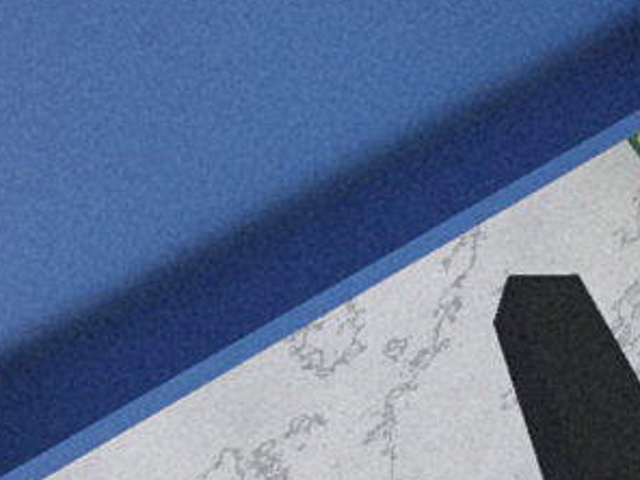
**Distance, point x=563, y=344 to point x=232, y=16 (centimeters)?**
A string stretched from point x=563, y=344 to point x=232, y=16 would measure 10.5 centimeters.

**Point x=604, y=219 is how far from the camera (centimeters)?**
The distance between the lens and point x=604, y=219 is 29.1 centimeters.

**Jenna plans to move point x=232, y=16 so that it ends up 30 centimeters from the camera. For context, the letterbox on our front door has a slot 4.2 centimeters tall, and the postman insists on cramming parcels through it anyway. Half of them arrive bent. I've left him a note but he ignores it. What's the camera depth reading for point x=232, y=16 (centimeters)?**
Point x=232, y=16 is at a depth of 17.2 centimeters.

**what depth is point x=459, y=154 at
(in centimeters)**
The depth of point x=459, y=154 is 22.2 centimeters.

